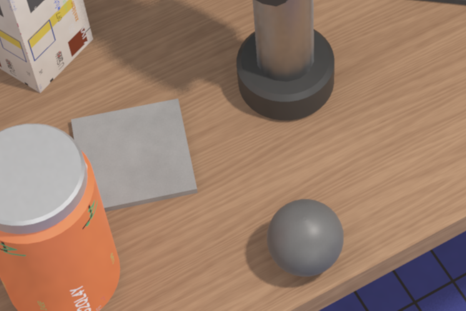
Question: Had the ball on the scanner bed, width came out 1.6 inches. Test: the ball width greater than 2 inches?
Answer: no

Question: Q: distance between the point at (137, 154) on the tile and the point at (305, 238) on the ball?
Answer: 5 inches

